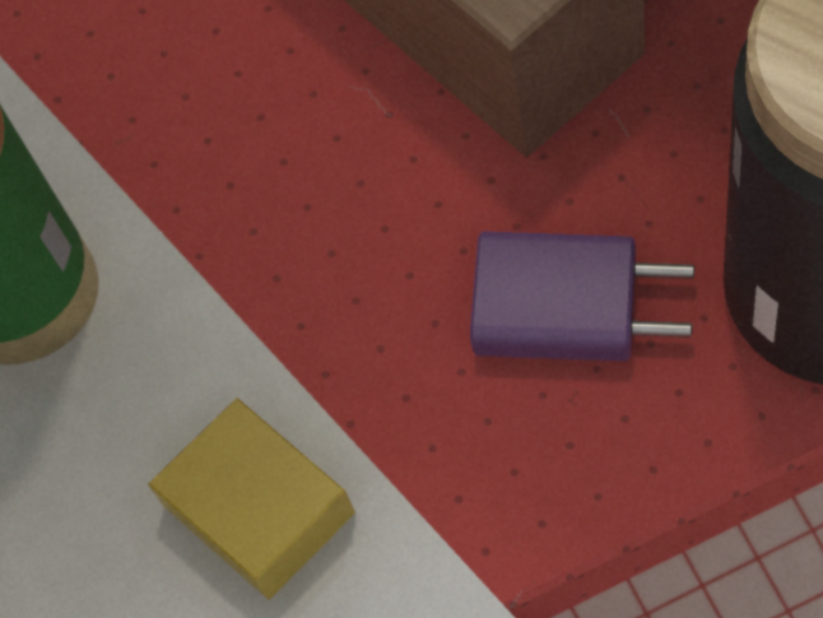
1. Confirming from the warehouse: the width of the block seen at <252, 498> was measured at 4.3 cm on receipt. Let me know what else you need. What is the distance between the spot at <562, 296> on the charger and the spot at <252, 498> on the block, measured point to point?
9.9 cm
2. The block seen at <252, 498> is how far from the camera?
48.7 cm
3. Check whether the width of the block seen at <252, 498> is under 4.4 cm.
yes
